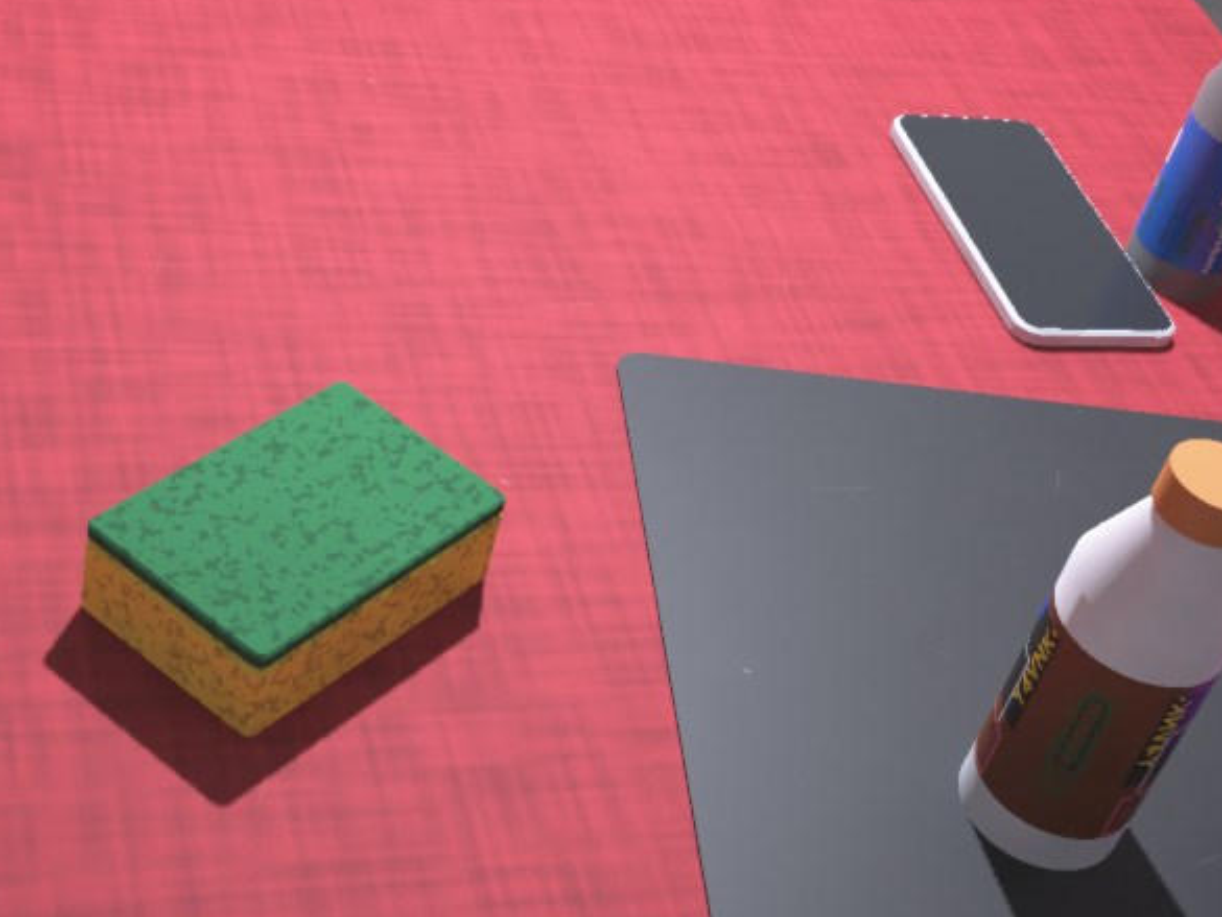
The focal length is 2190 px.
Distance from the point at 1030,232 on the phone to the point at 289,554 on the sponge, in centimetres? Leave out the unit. 41.5
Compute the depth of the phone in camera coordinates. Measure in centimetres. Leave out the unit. 91.9
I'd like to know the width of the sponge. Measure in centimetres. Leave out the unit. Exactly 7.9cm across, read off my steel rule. 7.9
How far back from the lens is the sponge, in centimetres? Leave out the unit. 64.5
